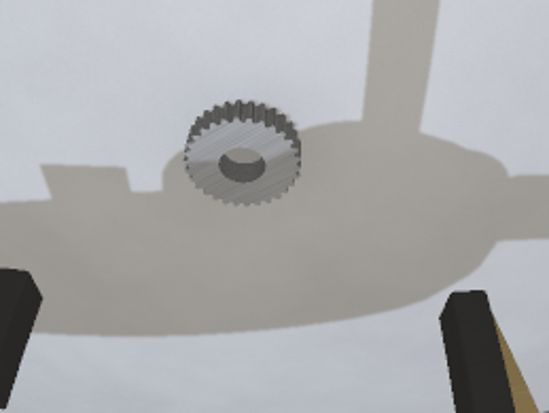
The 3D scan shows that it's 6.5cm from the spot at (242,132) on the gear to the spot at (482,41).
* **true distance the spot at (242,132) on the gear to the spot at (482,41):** 6.5cm
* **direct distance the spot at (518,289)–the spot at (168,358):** 16cm
